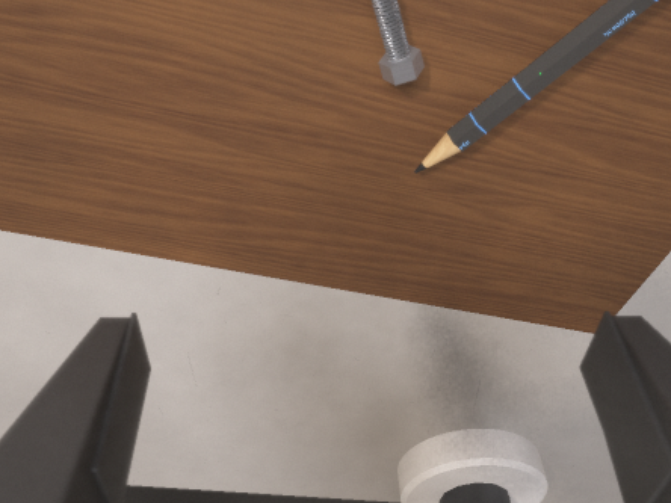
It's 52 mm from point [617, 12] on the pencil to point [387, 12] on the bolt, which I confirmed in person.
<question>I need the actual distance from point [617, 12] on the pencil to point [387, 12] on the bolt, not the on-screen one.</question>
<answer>Straight line: 52 mm.</answer>
